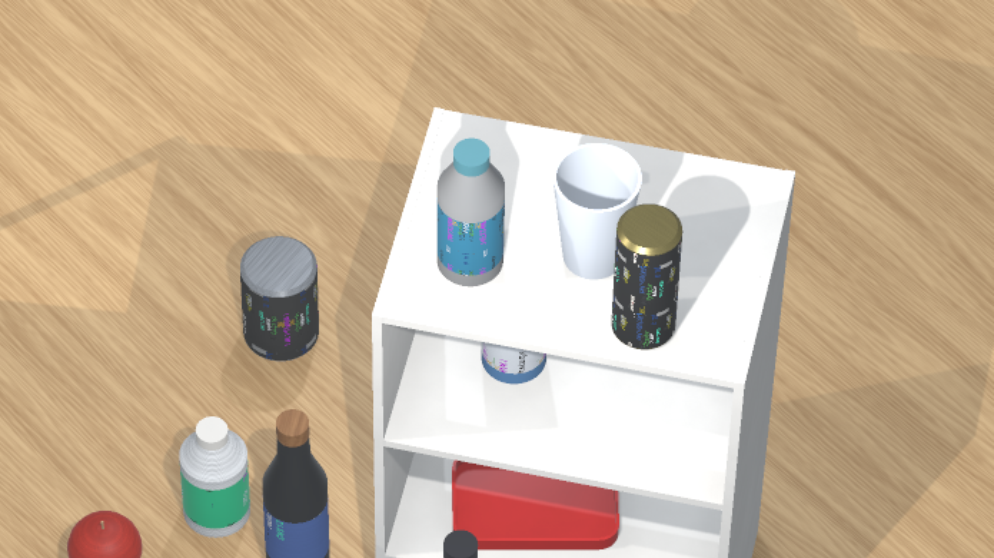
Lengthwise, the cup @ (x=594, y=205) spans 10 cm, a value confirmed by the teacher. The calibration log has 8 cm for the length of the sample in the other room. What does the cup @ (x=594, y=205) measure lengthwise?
10 cm
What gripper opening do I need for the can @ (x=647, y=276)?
5 cm
